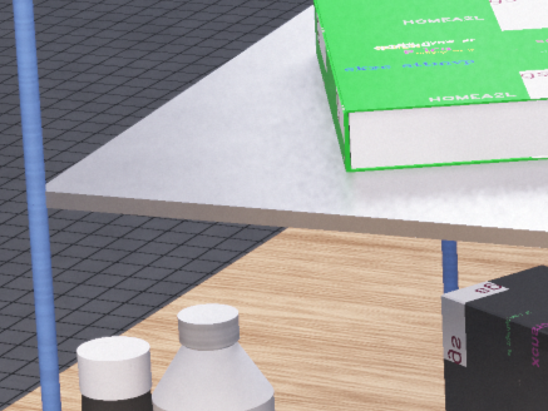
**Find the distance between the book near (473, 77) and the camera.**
~5.7 ft

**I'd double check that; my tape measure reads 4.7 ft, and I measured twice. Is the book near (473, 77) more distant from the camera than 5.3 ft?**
Nope

